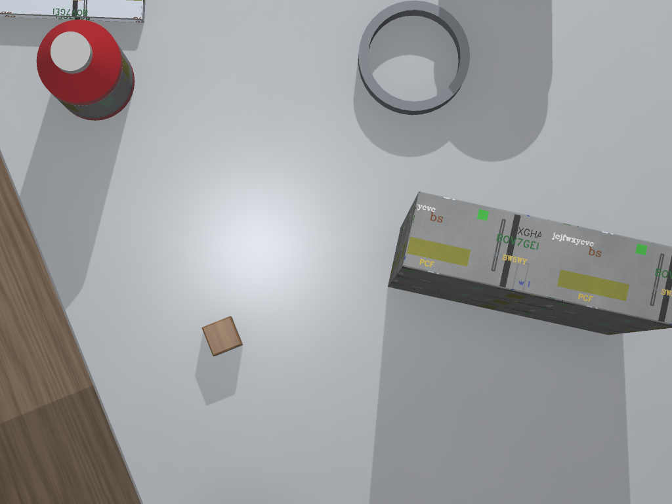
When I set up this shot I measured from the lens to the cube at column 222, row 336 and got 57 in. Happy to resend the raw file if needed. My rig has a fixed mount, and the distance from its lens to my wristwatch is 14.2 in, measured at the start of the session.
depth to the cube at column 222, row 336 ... 57 in
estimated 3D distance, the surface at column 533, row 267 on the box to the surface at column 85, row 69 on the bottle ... 15.8 in
